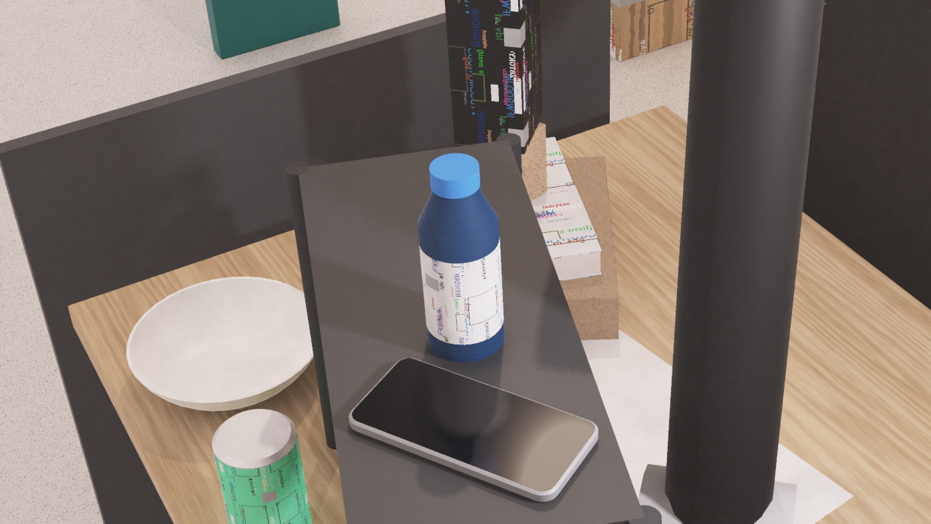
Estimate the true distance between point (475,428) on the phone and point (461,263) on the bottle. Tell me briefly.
They're about 10 cm apart.
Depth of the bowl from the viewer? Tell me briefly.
Looks like 142.7 cm.
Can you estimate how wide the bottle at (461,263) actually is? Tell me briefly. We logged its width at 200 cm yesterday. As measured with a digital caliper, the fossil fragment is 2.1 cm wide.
I think there's been a mix-up: it looks like 4.9 cm, not 200 cm.
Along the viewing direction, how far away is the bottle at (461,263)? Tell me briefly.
Close to 89.9 cm.
